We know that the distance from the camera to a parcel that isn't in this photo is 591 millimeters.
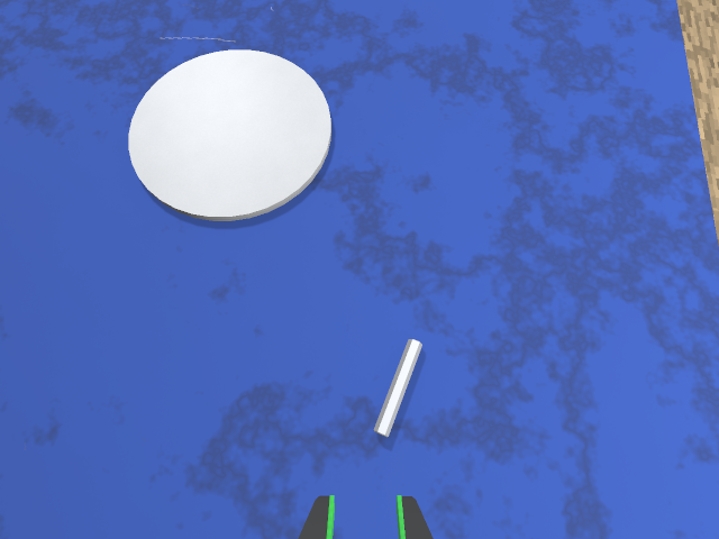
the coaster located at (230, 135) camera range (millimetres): 217
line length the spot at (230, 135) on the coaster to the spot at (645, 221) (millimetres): 195
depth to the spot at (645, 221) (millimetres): 206
